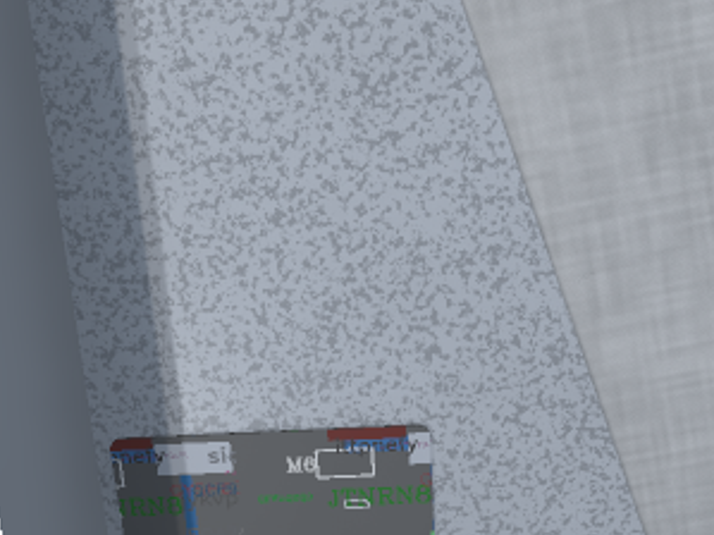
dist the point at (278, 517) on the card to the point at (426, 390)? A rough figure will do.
Roughly 6 centimeters.
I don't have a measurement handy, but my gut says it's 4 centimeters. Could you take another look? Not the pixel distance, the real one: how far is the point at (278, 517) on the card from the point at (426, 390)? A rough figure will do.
Roughly 6 centimeters.
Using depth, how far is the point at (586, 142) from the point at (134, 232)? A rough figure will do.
Roughly 11 centimeters.
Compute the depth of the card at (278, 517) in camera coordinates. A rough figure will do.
Roughly 25 centimeters.
